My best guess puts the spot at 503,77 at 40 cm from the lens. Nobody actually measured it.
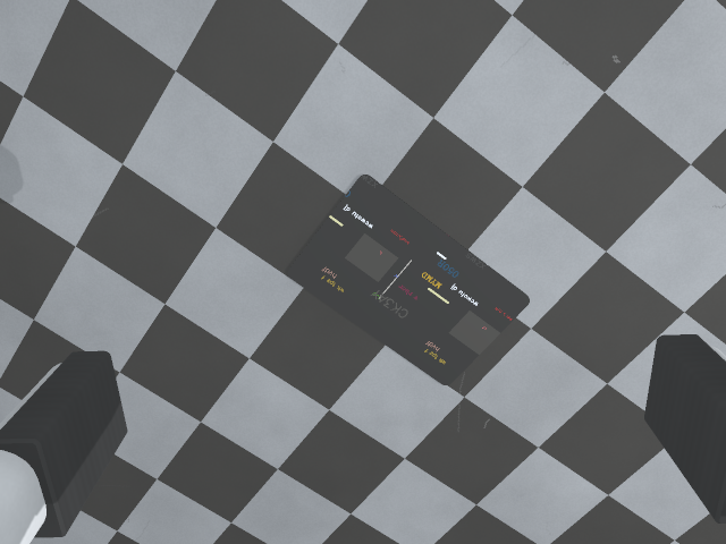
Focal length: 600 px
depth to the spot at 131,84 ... 22.4 cm
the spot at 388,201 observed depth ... 23.3 cm
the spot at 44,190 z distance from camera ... 24.2 cm
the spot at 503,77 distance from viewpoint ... 21.4 cm
